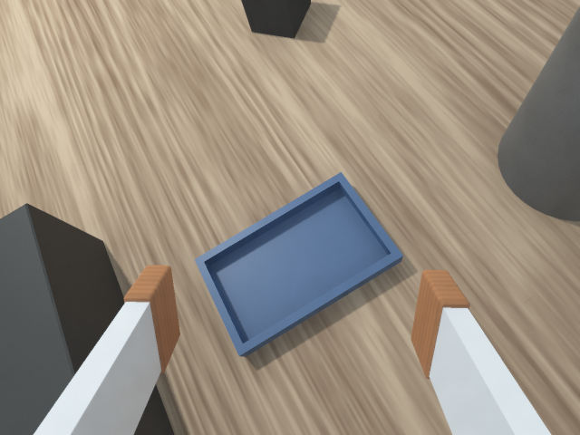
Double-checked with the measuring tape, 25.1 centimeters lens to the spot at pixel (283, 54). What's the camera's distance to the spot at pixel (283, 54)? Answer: 25.1 centimeters
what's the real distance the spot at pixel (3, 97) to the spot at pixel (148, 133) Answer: About 13.5 centimeters
